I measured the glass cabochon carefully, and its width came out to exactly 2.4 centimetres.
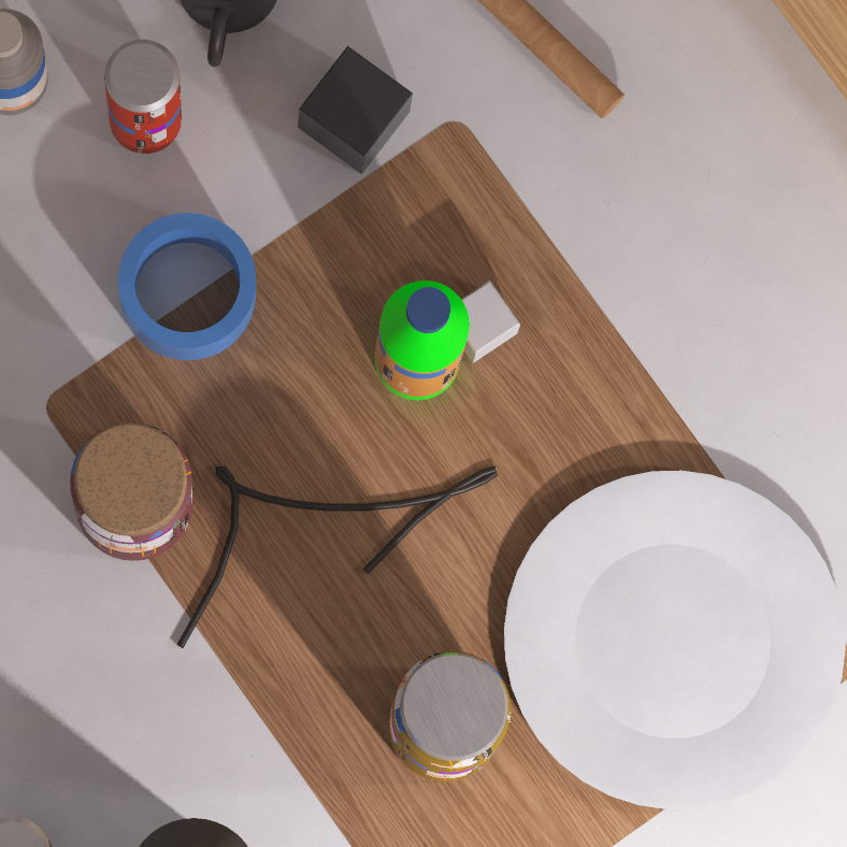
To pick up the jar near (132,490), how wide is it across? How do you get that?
Depth ≈ 300.5 cm
Edge pixels: (72, 497), (192, 485)
Size in the image = √((192 - 72)² + (497 - 485)²) = 121 px
Focal length ≈ 4330 px
Real size = depth · size in the image / focal length = 300.5 · 121 / 4330 = 8.4 cm
